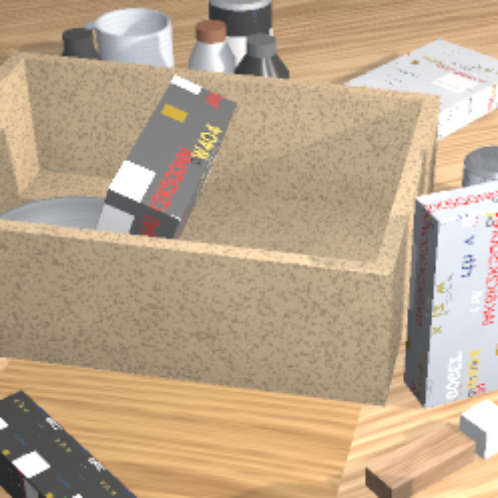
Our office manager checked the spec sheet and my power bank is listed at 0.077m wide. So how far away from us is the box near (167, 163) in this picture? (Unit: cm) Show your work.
True size ~ 6.0 cm
Edges: (131, 150), (203, 184)
Size in pixels = sqrt((203 - 131)**2 + (184 - 150)**2) = 80 px
Focal length ~ 1220 px
Depth = focal length * true size / size in pixels = 1220 * 6.0 / 80 = 91.5 cm
